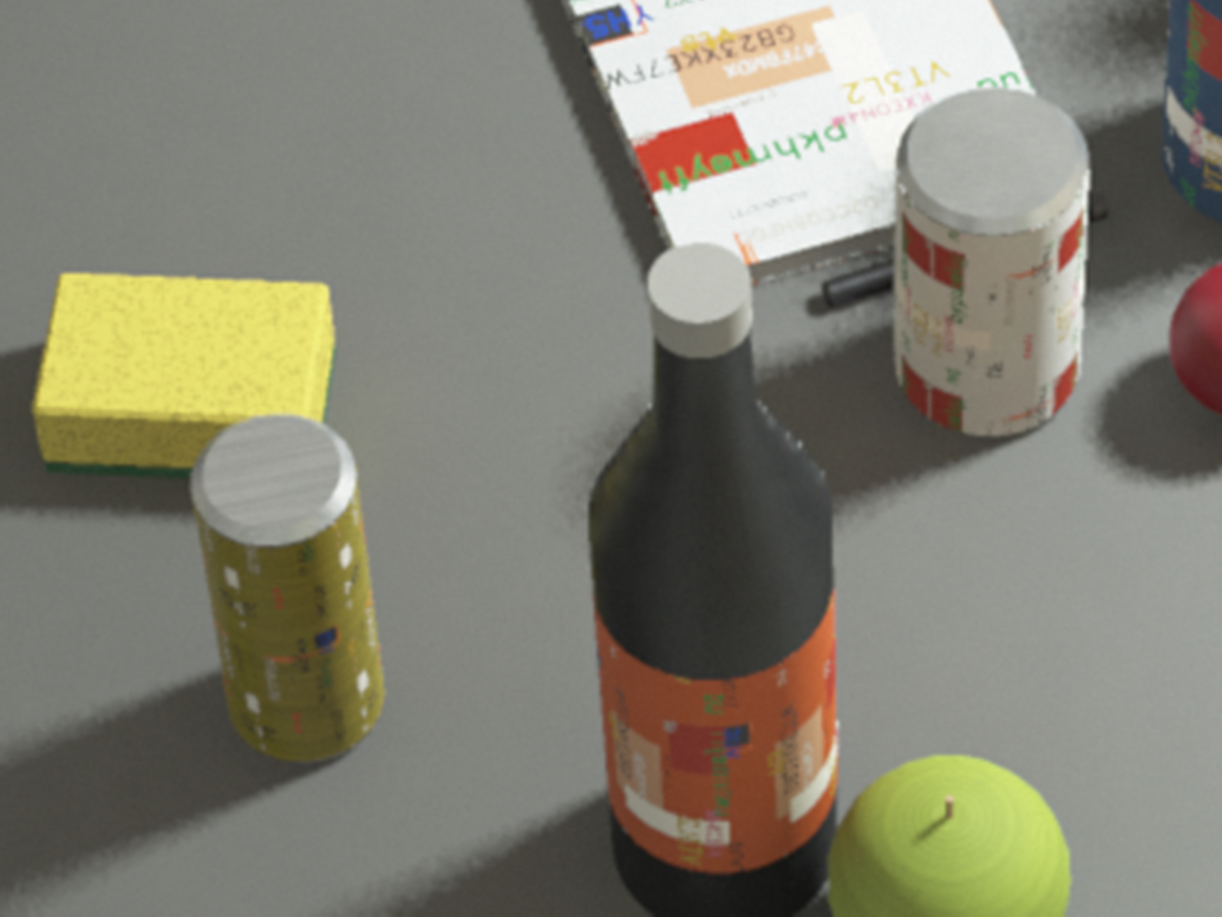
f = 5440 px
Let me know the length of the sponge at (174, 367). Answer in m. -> 0.1
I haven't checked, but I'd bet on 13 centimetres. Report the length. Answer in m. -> 0.1
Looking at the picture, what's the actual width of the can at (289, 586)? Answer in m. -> 0.05
